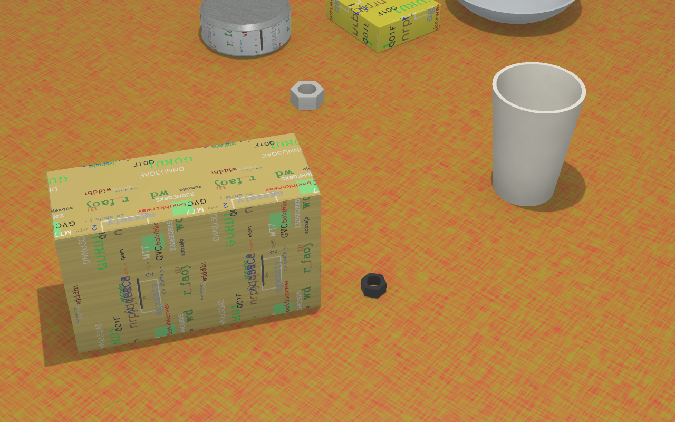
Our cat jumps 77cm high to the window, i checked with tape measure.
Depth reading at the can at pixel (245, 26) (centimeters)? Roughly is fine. 96
